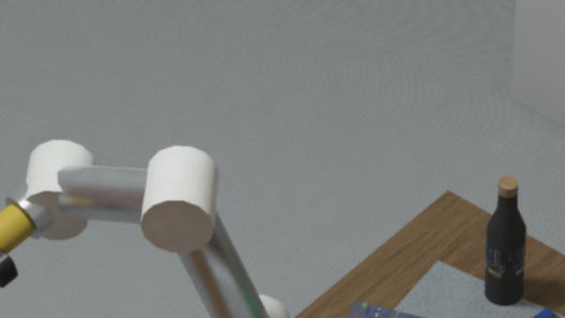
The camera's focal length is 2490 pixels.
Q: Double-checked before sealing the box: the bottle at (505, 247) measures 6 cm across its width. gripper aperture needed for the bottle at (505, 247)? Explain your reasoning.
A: Actual size = 6.0 cm (given)
No estimate is needed, so the answer is 6.0 cm.
